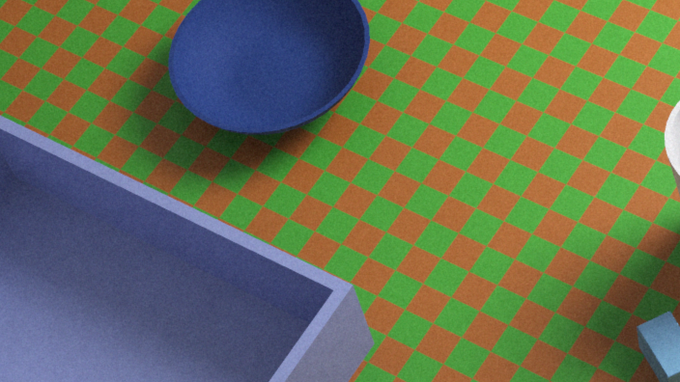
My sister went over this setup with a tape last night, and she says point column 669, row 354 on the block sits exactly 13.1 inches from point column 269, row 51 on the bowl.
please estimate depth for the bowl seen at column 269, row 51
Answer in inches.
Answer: 45.1
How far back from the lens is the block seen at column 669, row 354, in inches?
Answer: 37.7
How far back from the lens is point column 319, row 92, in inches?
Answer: 44.1
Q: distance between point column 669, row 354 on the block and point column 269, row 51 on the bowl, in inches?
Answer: 13.1
